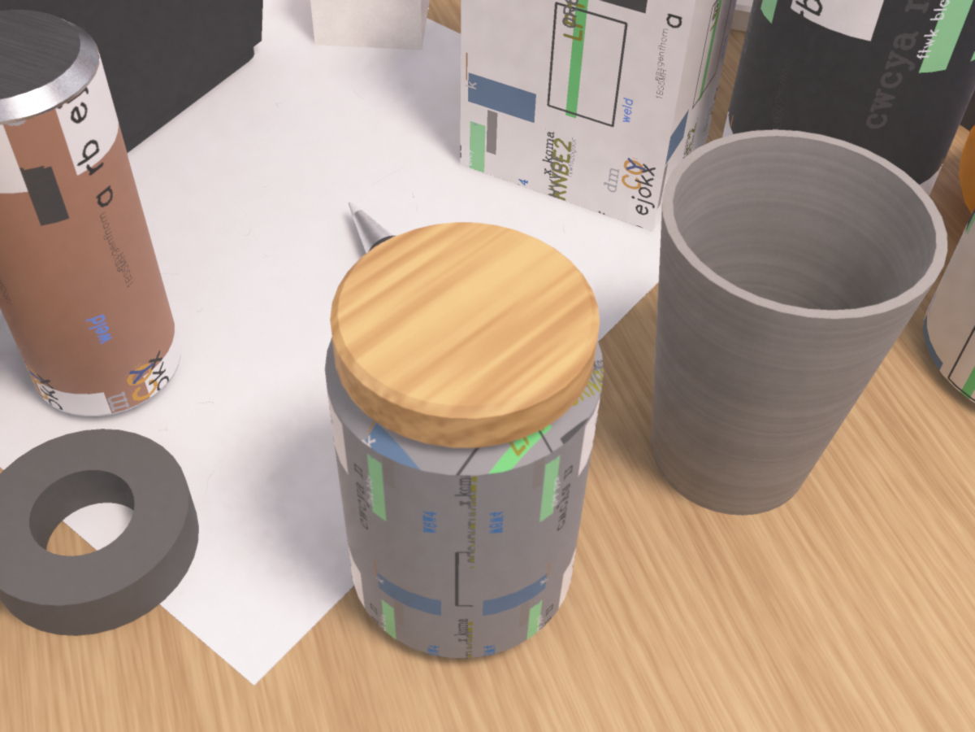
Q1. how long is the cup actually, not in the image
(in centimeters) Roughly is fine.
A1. 12

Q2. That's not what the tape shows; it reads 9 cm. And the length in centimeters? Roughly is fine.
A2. 9

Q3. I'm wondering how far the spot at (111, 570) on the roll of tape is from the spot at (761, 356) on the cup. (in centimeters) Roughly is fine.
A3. 15

